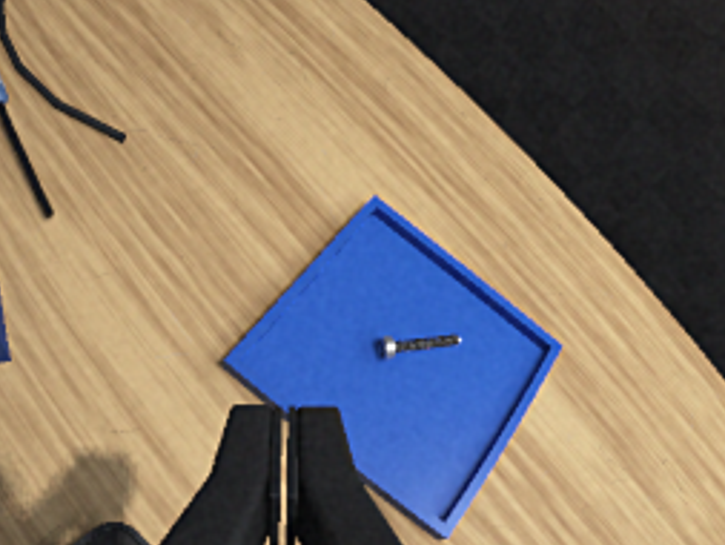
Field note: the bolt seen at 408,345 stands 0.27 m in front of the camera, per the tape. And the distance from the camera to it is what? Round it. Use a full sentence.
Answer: Along the camera's viewing axis, the bolt seen at 408,345 is 0.27 m out.
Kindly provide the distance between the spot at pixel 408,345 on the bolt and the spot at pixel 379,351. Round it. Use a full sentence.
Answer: The 3D distance between the spot at pixel 408,345 on the bolt and the spot at pixel 379,351 comes to 0.01 m.
